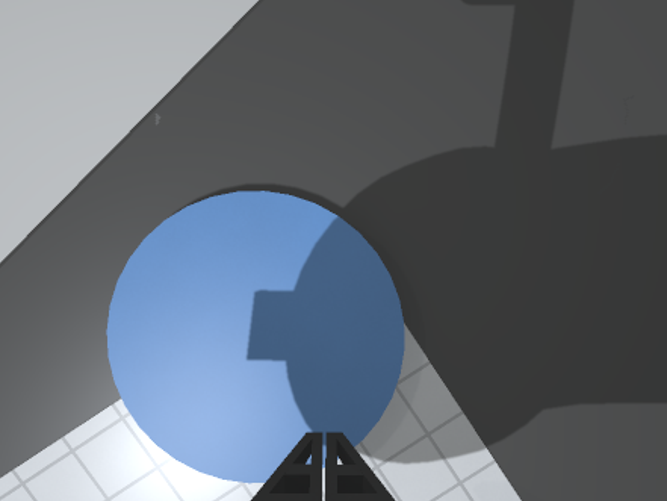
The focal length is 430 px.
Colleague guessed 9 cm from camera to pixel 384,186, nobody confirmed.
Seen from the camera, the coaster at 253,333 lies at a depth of 12 cm.
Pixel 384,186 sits 12 cm from the camera.
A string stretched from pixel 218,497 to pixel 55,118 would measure 98 cm.
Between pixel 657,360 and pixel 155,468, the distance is 15 cm.
